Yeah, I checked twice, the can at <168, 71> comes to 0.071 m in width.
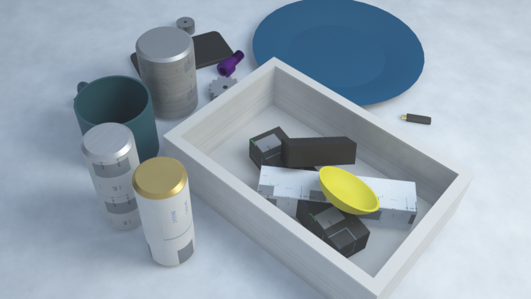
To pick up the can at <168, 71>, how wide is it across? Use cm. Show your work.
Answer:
Real span ≈ 7.1 cm, as given
There's nothing to calculate: the width is 7.1 cm.
